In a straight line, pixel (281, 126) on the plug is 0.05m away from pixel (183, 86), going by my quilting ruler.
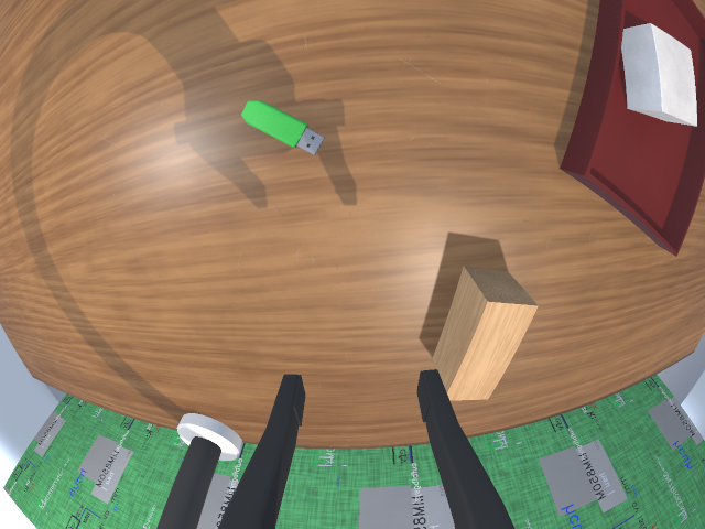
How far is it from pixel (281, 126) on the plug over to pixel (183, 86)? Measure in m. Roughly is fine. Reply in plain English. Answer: It's 0.05m, as stated.
